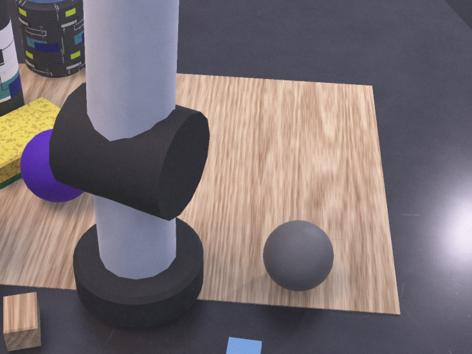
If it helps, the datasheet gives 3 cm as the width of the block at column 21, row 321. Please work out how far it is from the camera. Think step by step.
True span ≈ 3.0 cm (given)
Edges: (3, 324), (39, 318)
Apparent span = √((39 − 3)² + (324 − 318)²) = 36 px
Focal length ≈ 780 px
Distance = focal length × true span ÷ apparent span = 780 × 3.0 ÷ 36 = 65.0 cm
